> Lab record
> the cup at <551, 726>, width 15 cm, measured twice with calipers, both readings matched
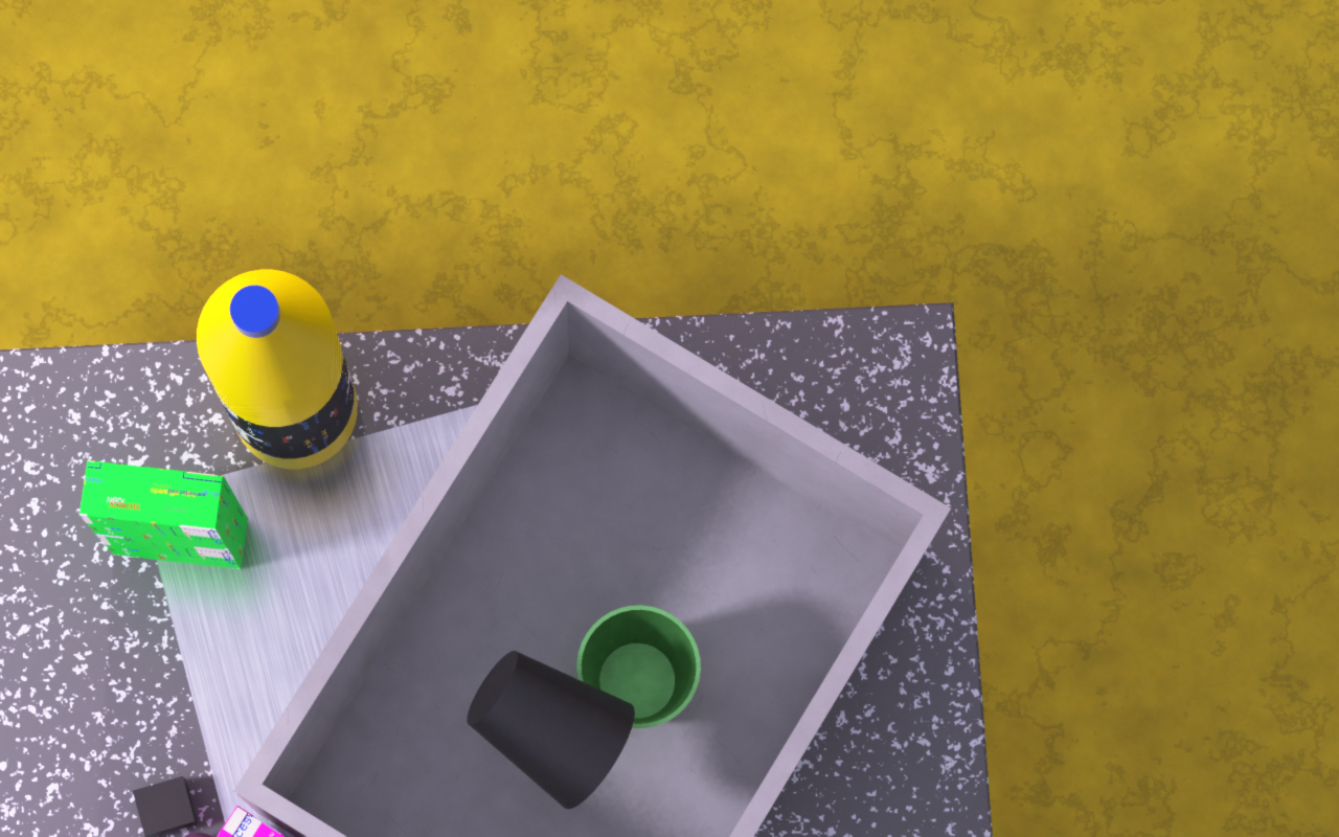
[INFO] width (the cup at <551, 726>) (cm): 15
